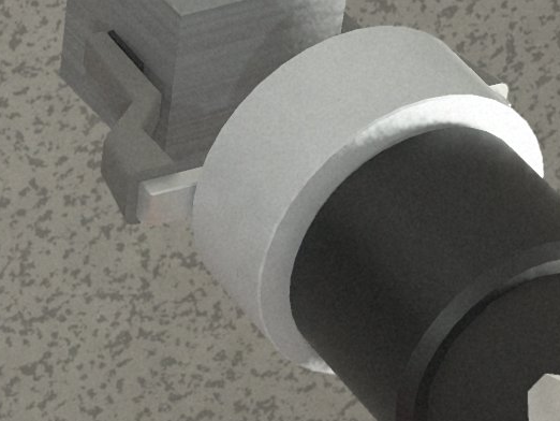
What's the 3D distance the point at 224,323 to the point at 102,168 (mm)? 2166 mm
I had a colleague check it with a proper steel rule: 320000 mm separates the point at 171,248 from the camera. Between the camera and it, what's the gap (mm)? 320000 mm can't be right. It looks like about 2918 mm.
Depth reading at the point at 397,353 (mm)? 760 mm
